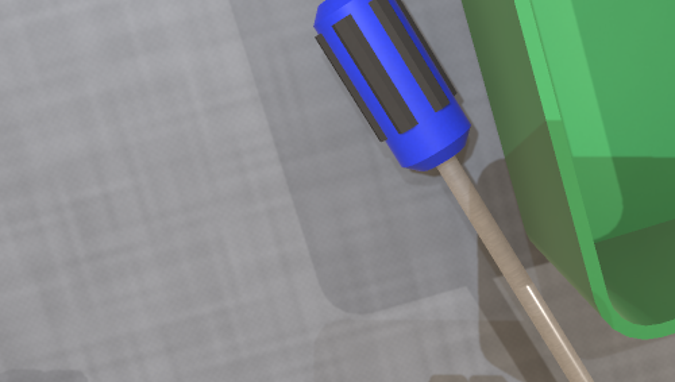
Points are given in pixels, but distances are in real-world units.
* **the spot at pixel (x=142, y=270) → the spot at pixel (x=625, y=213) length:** 109 millimeters
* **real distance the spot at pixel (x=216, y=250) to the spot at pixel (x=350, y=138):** 39 millimeters
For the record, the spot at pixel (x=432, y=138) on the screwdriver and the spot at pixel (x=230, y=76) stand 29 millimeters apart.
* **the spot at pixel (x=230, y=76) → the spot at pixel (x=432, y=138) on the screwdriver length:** 29 millimeters
